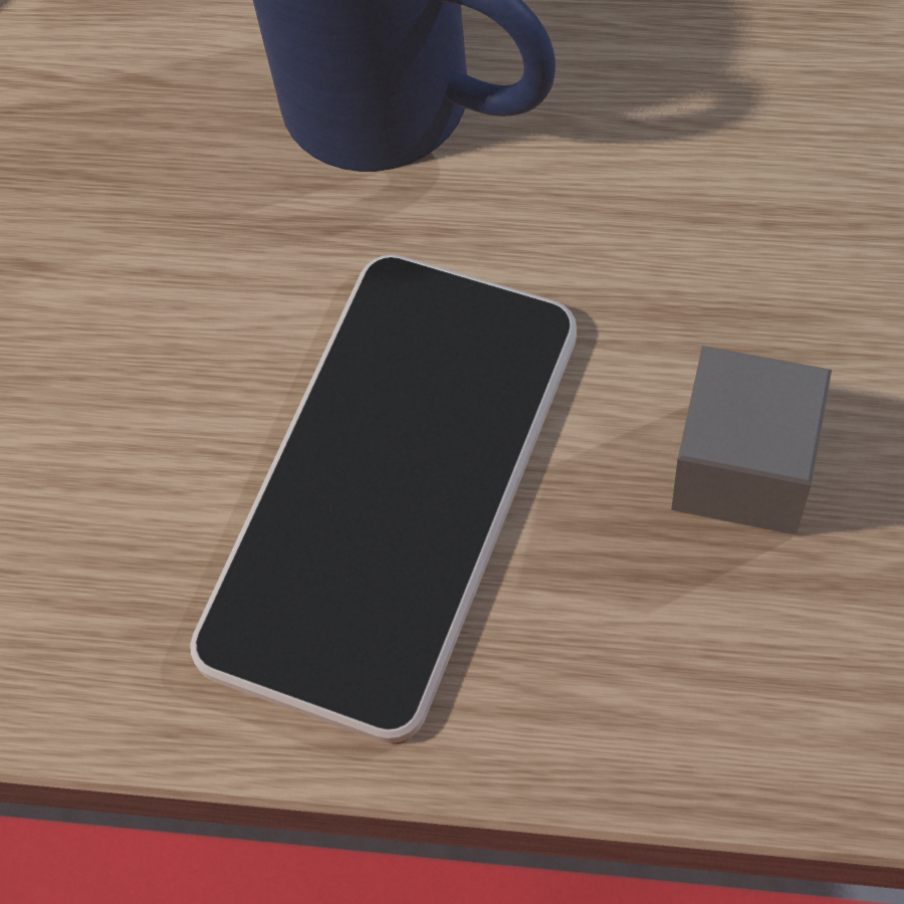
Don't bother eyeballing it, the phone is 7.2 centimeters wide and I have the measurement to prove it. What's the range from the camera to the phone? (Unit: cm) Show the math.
Actual size = 7.2 cm (your figure)
Endpoints: (279, 449), (497, 536)
Size in pixels = √((497 - 279)² + (536 - 449)²) = 235 px
Focal length ≈ 1740 px
Depth = focal length · actual size / size in pixels = 1740 · 7.2 / 235 = 53.3 cm
